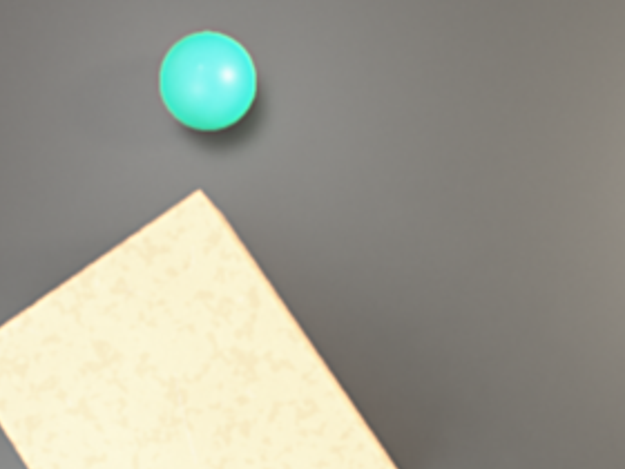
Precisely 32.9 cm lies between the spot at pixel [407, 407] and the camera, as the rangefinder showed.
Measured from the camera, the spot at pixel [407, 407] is 32.9 cm away.
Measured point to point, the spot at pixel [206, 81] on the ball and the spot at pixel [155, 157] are 4.5 cm apart.
